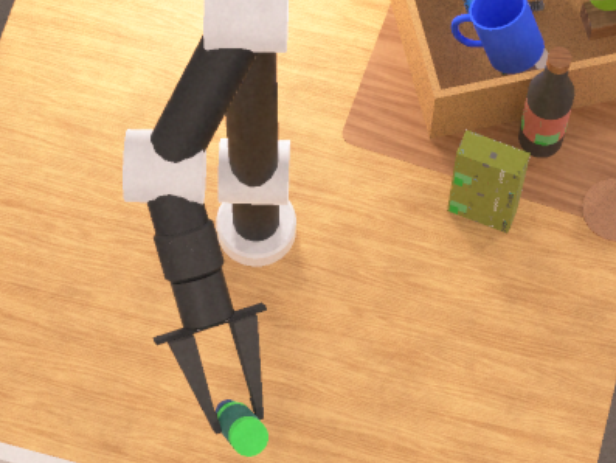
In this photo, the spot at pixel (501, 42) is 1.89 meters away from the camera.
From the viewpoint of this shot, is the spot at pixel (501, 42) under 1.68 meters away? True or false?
False.
